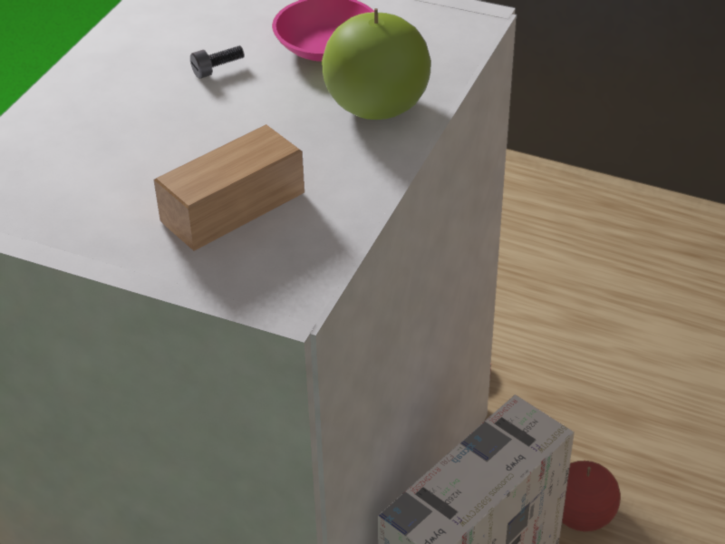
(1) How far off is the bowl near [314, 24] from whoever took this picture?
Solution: 97.1 centimeters
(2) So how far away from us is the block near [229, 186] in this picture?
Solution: 78.5 centimeters
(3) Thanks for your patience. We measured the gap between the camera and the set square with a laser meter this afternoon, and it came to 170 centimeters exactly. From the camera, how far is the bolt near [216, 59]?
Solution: 92.7 centimeters
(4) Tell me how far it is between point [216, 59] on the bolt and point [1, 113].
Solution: 199.9 centimeters
